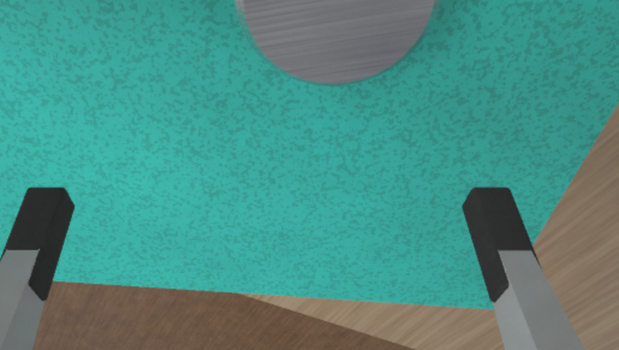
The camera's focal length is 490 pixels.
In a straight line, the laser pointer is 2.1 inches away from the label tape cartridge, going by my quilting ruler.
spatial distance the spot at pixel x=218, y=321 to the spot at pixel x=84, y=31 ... 74.3 inches.
